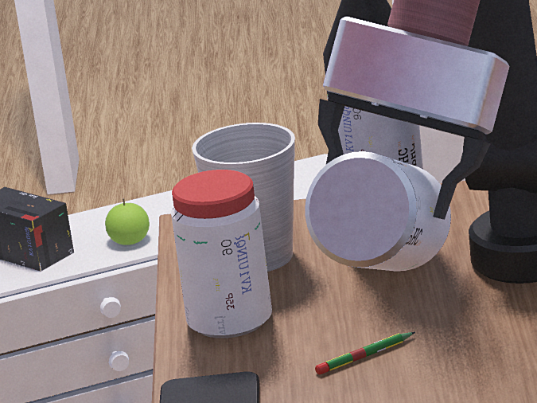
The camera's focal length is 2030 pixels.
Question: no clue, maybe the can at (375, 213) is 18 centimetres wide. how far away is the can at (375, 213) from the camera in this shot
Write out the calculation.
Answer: Physical span: about 7.2 cm
Edges: (361, 267), (394, 159)
Span in the image = sqrt((394 - 361)^2 + (267 - 159)^2) = 113 px
Depth = focal length * physical span / span in the image = 2030 * 7.2 / 113 = 129.3 cm
